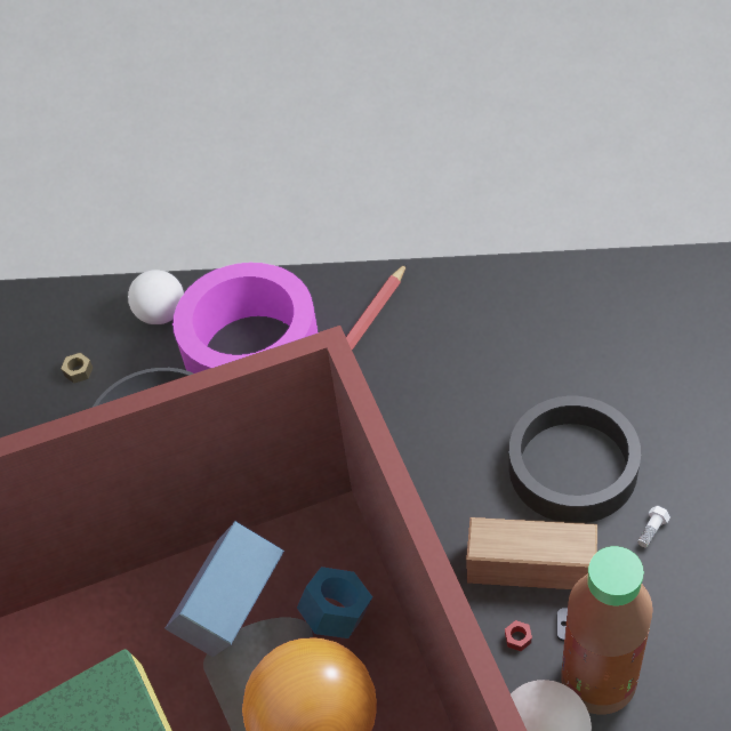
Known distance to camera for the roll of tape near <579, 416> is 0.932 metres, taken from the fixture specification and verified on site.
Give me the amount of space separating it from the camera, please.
0.932 metres
